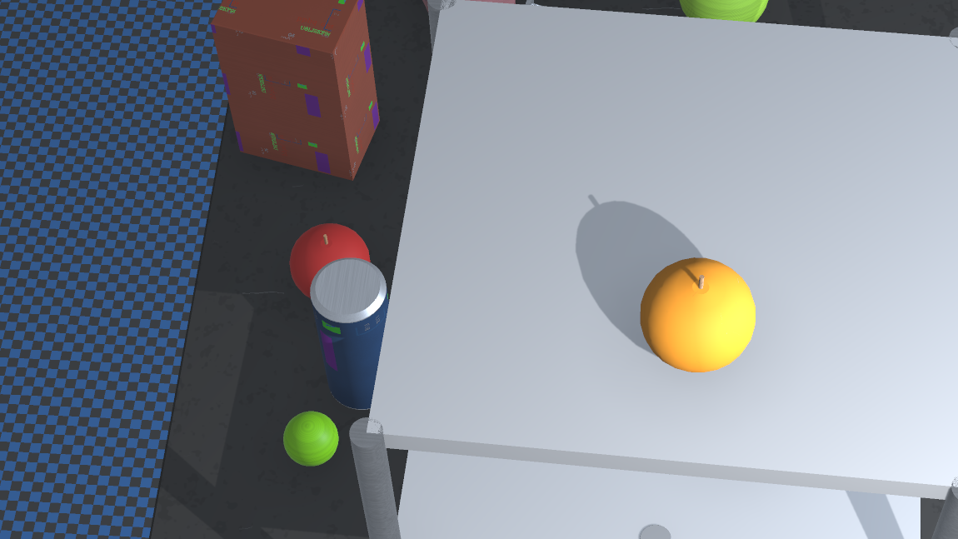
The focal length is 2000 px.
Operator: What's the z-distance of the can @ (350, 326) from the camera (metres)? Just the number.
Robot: 1.38
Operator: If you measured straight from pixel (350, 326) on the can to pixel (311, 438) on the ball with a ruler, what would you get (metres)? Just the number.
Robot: 0.1
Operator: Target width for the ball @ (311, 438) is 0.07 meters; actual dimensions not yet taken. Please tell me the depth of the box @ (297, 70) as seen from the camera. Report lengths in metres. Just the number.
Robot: 1.49
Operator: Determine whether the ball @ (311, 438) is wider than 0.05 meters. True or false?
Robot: False
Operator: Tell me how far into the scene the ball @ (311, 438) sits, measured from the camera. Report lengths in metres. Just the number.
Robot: 1.43
